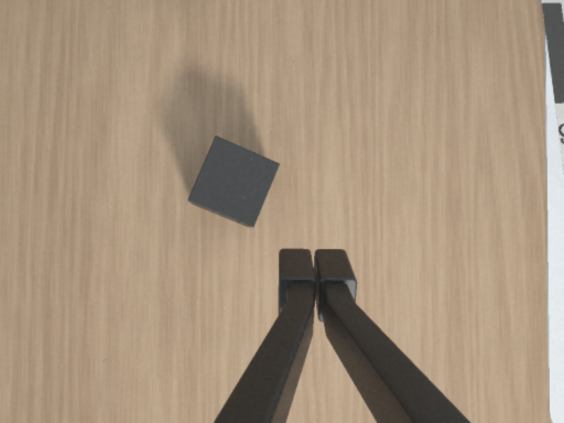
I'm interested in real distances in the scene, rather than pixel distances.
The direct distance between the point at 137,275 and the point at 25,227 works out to 5.9 cm.
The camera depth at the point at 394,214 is 22.7 cm.
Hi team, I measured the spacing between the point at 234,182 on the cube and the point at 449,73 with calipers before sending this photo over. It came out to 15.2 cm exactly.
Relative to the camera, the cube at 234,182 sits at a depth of 18 cm.
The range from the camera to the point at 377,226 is 22.5 cm.
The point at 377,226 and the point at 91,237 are 15.4 cm apart.
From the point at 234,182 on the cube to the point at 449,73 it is 15.2 cm.
